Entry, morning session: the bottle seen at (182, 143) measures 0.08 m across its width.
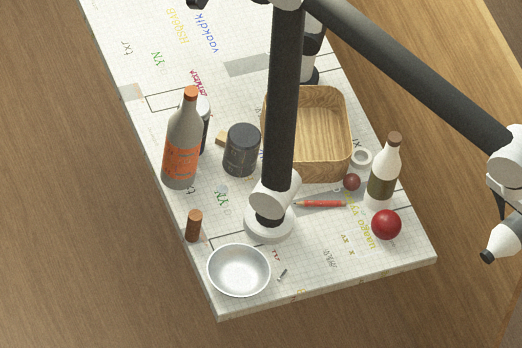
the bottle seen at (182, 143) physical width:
0.08 m
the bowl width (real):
0.14 m
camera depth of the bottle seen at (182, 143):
5.08 m
